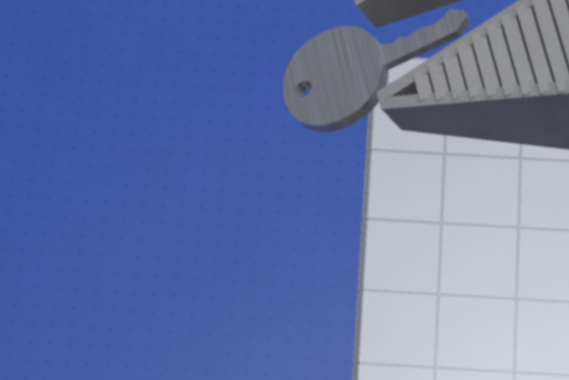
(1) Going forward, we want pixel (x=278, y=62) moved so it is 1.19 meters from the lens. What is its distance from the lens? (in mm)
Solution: Depth: 1633 mm.
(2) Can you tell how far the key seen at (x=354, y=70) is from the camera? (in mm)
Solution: Somewhere near 491 mm.
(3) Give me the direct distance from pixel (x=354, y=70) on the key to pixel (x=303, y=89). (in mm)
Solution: Close to 14 mm.
